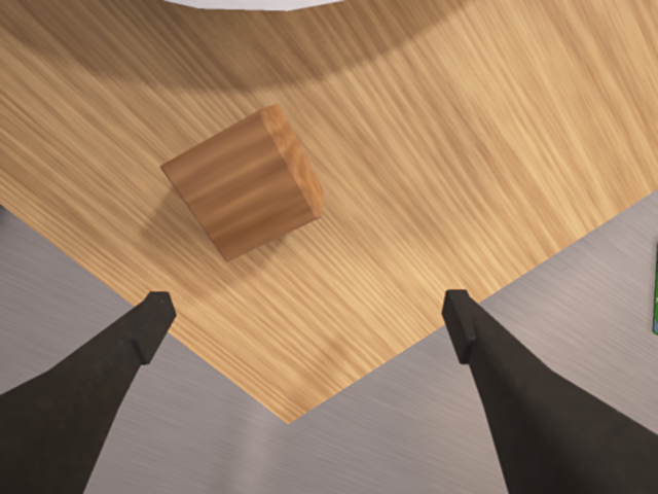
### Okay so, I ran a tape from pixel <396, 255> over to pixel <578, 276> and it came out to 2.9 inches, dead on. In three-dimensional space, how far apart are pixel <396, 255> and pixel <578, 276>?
2.9 inches

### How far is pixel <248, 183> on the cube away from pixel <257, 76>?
1.6 inches

